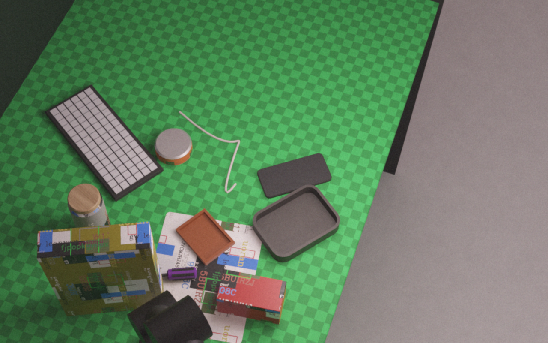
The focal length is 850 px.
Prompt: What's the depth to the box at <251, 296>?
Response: ~5.6 feet

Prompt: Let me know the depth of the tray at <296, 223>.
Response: ~6.1 feet

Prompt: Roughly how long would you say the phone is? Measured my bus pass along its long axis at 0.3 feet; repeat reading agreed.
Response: ~0.5 feet

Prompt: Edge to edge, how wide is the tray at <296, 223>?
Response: ~0.6 feet

